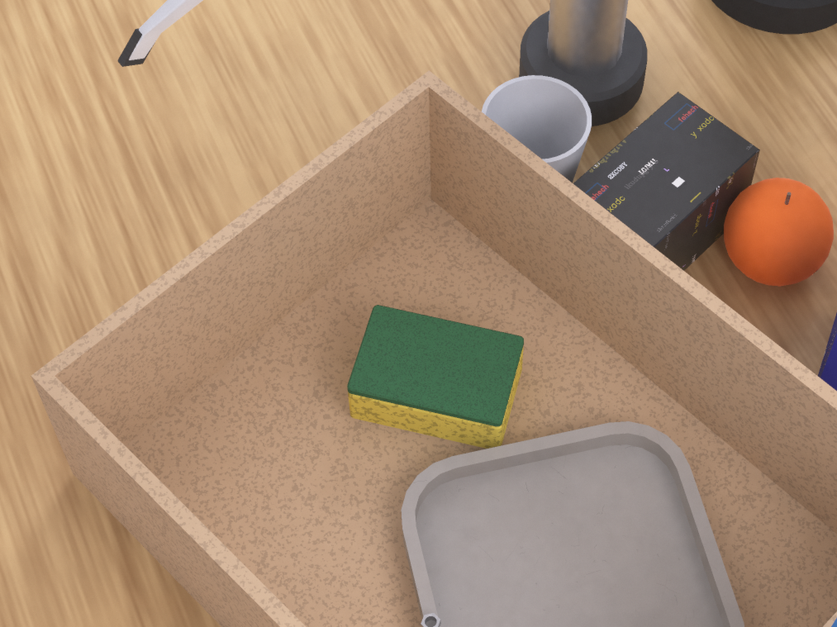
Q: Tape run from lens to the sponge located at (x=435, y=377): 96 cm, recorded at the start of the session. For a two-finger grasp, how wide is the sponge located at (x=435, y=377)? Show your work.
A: Depth ≈ 96.0 cm, as given
Opposite edges: (356, 358), (514, 394)
Size in the image = √((514 - 356)² + (394 - 358)²) = 162 px
Focal length ≈ 1710 px
Real size = depth × size in the image / focal length = 96.0 × 162 / 1710 = 9.1 cm
